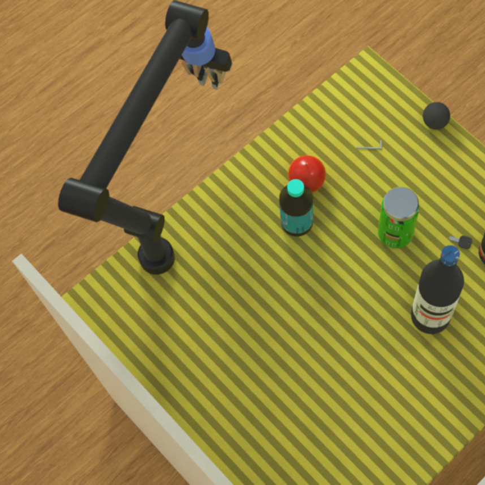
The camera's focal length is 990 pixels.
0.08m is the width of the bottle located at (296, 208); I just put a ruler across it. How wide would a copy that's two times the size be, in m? 0.16m
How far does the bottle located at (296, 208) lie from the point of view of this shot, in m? about 2.39m
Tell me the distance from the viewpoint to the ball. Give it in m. about 2.6m
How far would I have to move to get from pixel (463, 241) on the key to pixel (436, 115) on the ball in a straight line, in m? about 0.34m
